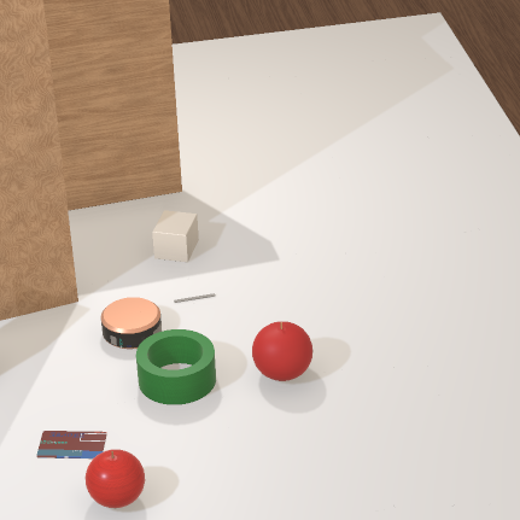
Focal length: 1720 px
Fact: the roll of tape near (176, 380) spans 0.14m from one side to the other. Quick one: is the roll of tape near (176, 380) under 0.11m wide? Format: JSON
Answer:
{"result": false}
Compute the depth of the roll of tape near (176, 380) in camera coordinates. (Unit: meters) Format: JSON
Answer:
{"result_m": 3.11}
